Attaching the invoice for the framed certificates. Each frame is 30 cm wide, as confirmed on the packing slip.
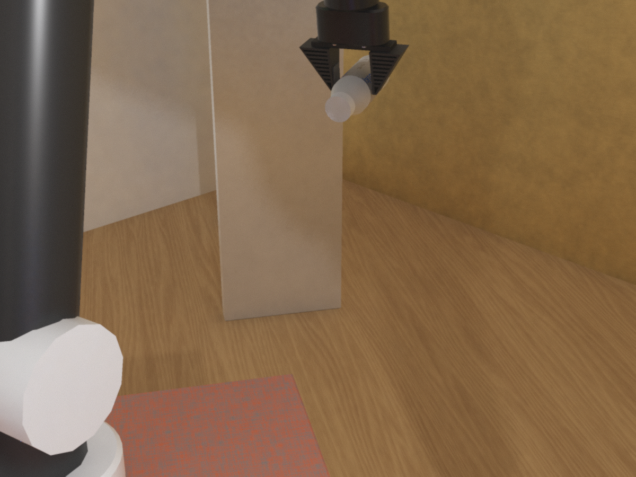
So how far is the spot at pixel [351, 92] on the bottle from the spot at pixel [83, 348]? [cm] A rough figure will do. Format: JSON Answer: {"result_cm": 46}
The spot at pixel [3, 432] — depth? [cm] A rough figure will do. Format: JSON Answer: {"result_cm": 63}
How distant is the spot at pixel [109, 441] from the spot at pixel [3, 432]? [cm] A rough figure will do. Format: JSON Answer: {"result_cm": 10}
